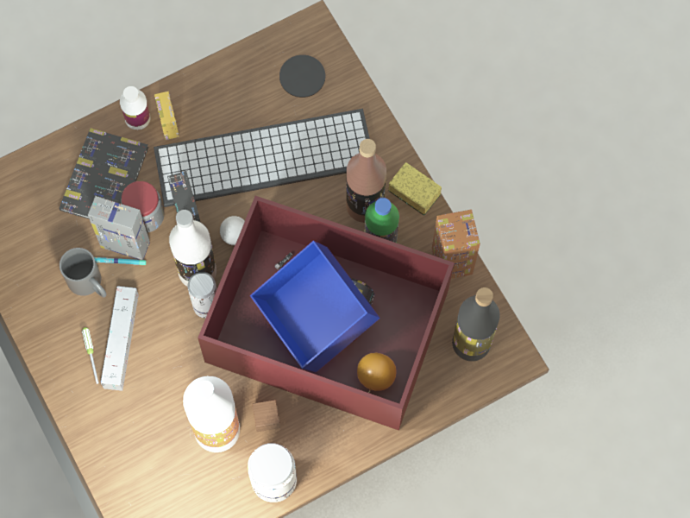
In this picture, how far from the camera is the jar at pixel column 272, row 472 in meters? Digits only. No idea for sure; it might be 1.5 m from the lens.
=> 2.97
